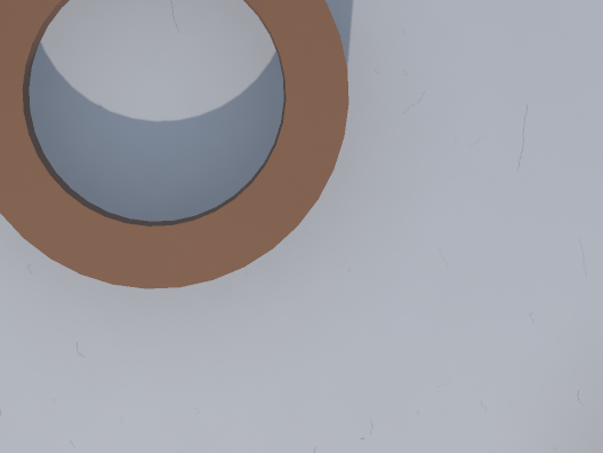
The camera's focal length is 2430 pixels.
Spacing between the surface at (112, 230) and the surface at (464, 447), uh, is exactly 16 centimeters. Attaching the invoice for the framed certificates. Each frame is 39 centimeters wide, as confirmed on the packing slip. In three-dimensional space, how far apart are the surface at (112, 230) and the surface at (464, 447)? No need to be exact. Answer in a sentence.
As the crow flies, the surface at (112, 230) to the surface at (464, 447) is 16 centimeters.
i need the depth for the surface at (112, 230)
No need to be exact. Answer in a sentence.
The distance from the camera to the surface at (112, 230) is 89 centimeters.
